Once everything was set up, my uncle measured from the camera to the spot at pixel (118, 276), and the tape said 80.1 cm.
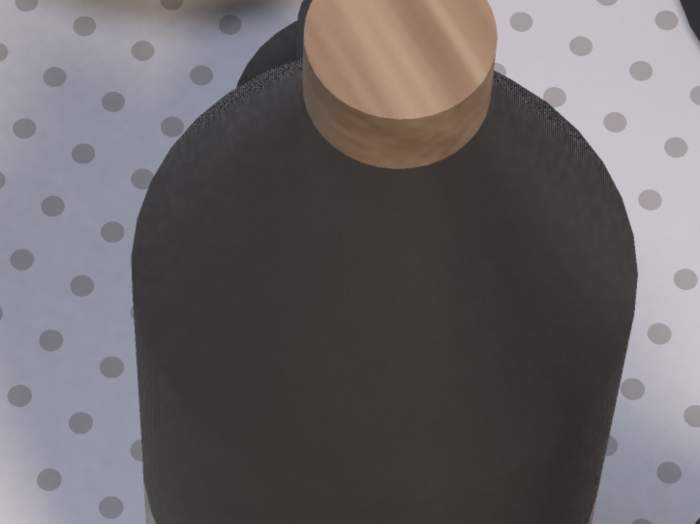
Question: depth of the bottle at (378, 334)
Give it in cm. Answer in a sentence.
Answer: The bottle at (378, 334) has a depth from the camera of 53.8 cm.

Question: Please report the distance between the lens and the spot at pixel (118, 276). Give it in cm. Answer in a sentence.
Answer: The depth of the spot at pixel (118, 276) is 80.1 cm.

